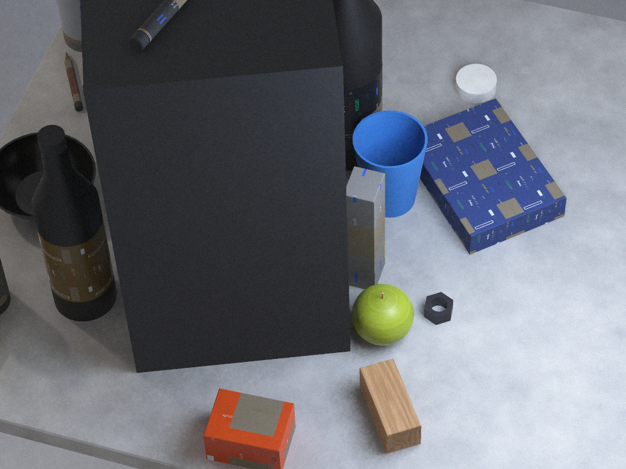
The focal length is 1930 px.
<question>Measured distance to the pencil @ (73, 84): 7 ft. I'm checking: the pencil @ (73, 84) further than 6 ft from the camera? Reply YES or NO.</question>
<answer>YES</answer>
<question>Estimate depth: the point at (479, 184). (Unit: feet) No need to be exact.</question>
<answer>7 ft</answer>
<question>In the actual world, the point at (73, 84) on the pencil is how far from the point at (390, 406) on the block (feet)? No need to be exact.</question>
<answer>2 ft</answer>
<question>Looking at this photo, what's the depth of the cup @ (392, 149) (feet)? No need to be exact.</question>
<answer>7 ft</answer>
